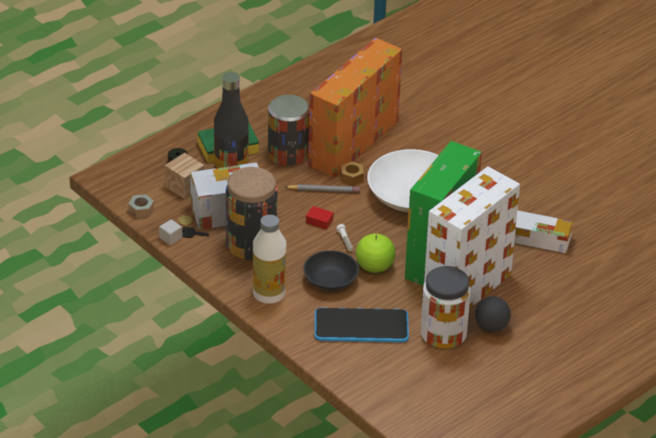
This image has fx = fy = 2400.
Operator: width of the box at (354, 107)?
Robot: 0.7 feet
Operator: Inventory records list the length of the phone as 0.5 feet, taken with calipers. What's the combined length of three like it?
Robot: 1.5 feet
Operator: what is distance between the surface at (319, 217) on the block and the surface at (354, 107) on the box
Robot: 0.7 feet
